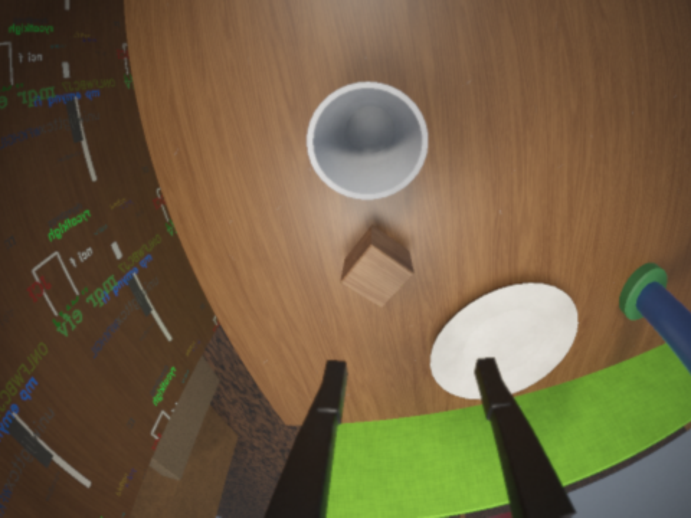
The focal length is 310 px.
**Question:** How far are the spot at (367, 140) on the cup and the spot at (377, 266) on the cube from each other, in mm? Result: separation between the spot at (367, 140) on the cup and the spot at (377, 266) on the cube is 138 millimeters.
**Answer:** 138 millimeters, going by the figure you gave.

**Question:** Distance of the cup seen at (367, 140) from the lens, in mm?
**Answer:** The camera is 316 millimeters from the cup seen at (367, 140).

